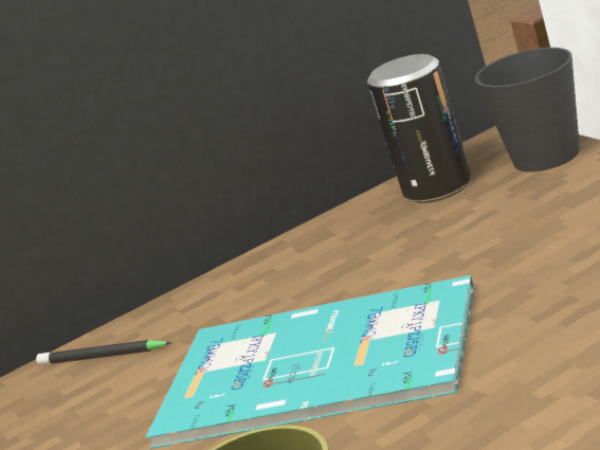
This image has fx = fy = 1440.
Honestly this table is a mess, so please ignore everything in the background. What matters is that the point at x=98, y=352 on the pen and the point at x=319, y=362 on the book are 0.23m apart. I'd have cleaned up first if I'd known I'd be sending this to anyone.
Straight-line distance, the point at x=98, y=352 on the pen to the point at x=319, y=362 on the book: 0.23m.
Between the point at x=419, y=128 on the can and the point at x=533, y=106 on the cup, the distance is 0.101m.
